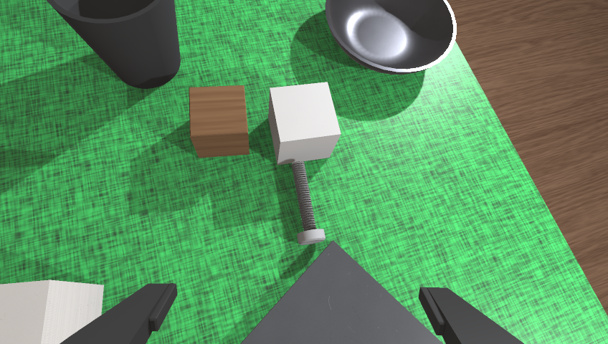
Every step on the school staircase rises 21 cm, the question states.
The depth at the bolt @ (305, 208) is 24 cm.
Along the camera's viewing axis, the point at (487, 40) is 125 cm out.
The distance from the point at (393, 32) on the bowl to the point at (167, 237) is 26 cm.
